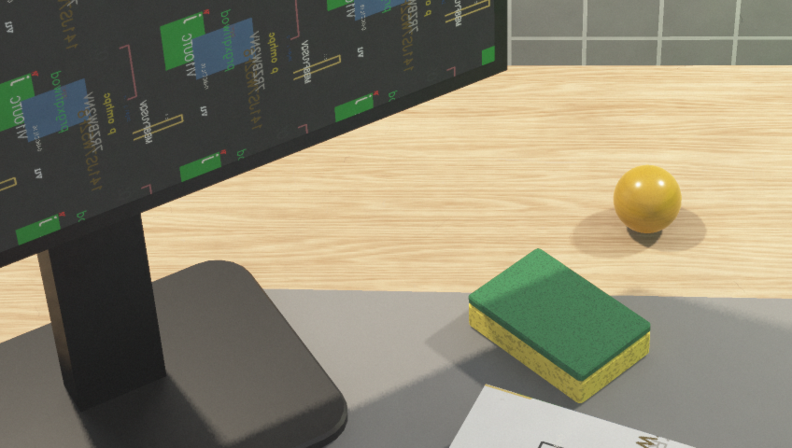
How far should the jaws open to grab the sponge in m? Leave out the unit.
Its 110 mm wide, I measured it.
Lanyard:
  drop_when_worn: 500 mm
0.11
